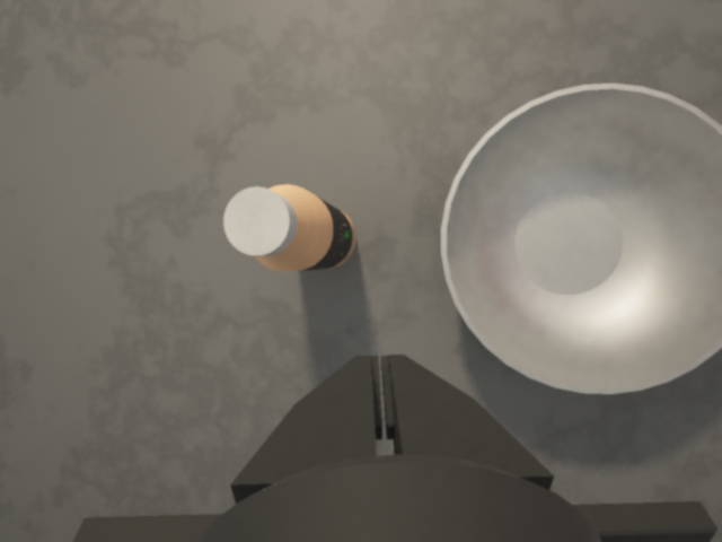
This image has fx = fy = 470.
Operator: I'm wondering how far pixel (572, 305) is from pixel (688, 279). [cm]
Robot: 6.7 cm
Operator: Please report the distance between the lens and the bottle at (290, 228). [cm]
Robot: 20.5 cm
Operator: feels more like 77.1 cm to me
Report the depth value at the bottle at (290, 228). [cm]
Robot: 20.5 cm
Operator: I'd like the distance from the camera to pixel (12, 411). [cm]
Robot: 38.2 cm
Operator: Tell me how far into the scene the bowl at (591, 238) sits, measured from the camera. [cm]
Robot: 31.3 cm
